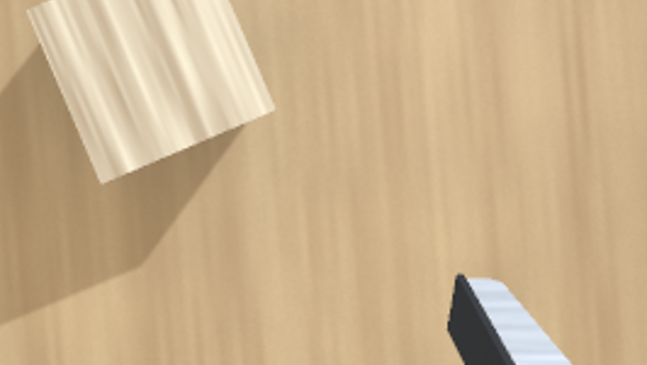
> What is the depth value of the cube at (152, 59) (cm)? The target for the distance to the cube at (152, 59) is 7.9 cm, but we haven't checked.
around 15 cm
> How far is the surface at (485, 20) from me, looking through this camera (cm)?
around 19.3 cm
